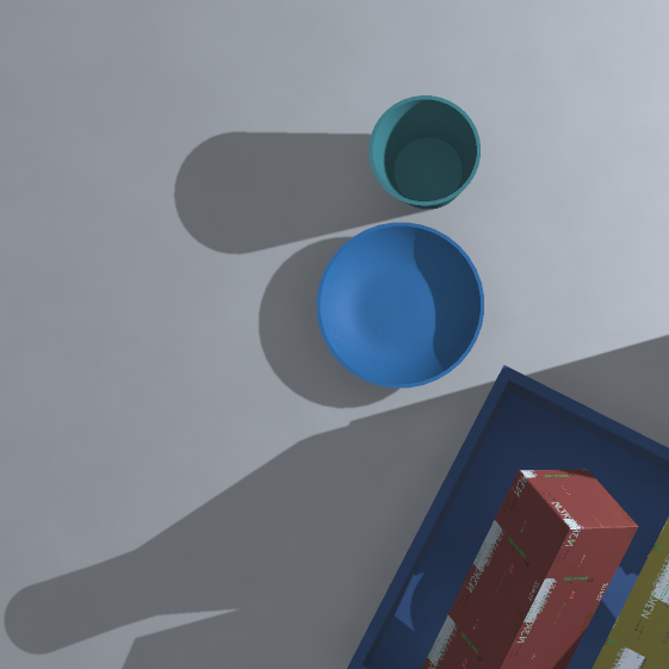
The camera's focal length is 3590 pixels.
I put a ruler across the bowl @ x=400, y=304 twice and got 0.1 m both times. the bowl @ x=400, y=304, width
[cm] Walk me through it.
Real size = 10.0 cm, as given
There's nothing to calculate: the width is 10.0 cm.
